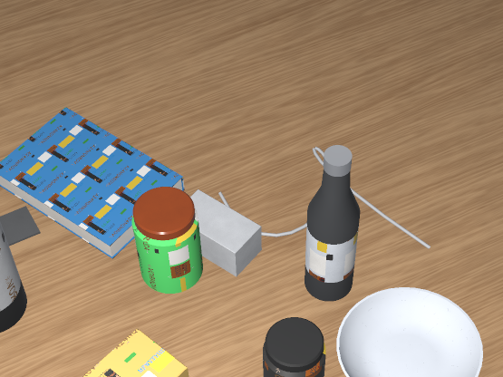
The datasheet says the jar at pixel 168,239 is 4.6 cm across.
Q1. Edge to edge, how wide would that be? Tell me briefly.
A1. 4.6 cm

